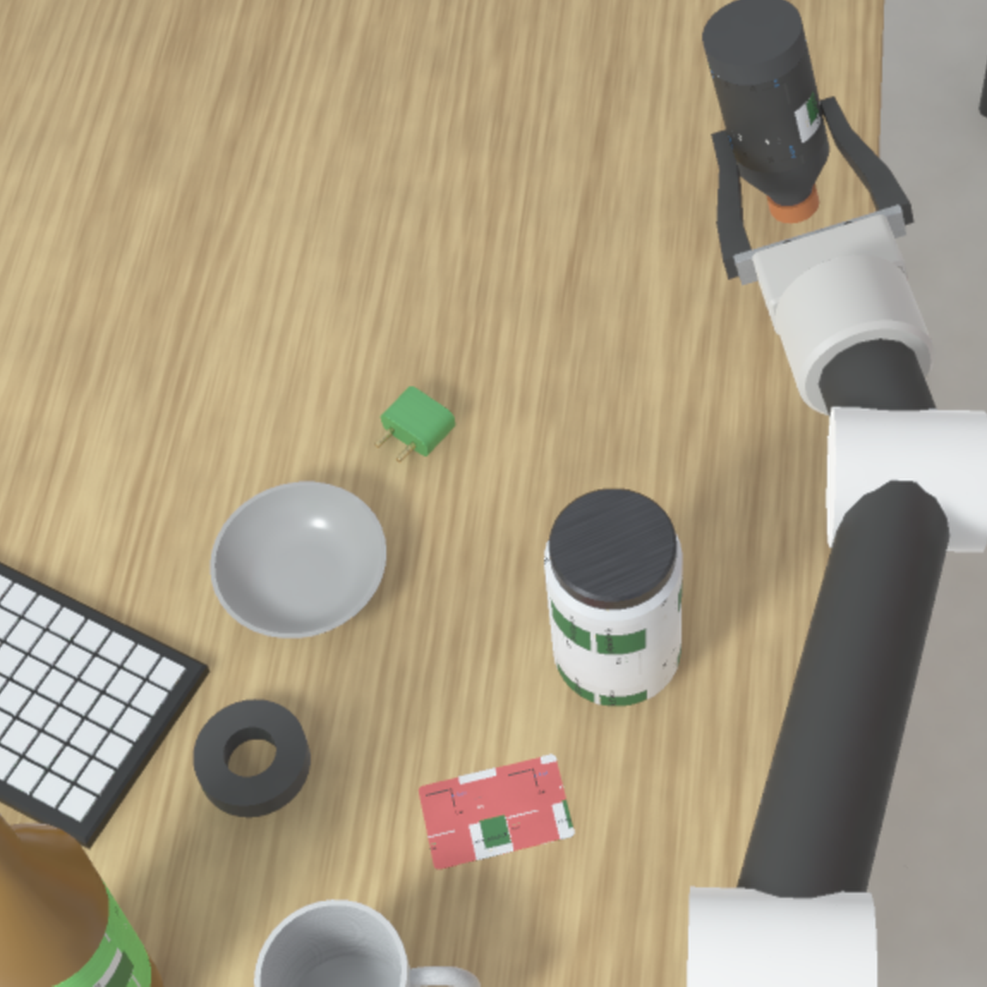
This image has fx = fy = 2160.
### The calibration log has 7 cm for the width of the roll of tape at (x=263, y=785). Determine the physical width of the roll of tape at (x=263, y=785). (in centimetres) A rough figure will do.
7 cm, going by the figure you gave.

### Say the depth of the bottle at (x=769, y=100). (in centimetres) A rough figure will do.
That's 123 cm.

